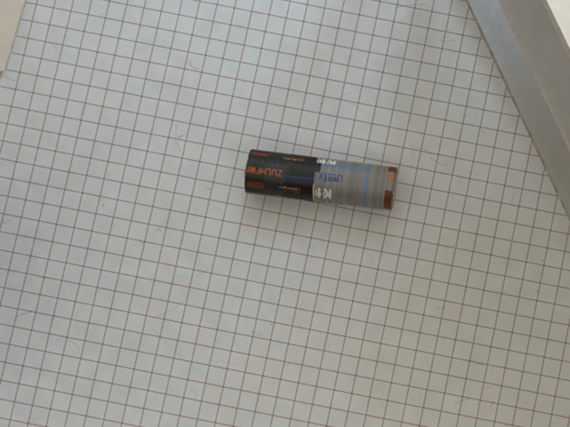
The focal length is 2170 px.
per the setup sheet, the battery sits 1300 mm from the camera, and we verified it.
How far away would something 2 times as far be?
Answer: 2600 mm.
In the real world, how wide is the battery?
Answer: 26 mm.
